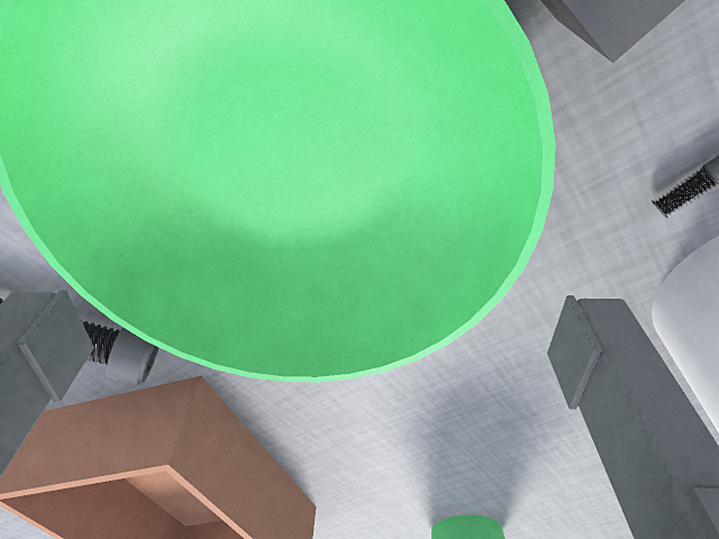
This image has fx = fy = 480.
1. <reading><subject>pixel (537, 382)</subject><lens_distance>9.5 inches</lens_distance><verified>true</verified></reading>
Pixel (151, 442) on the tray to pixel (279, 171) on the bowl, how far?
5.8 inches
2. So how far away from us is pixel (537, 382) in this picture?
9.5 inches
